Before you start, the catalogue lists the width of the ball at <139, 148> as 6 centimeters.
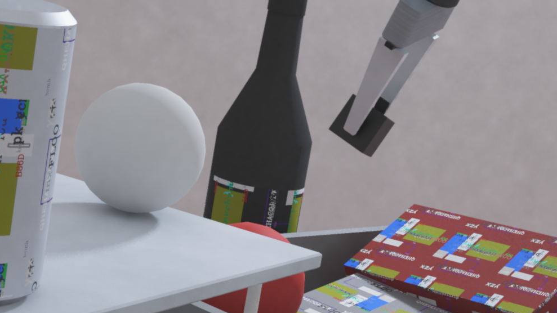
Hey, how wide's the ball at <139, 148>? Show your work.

Physical size = 6.0 cm (as stated)
So the width is 6.0 cm.
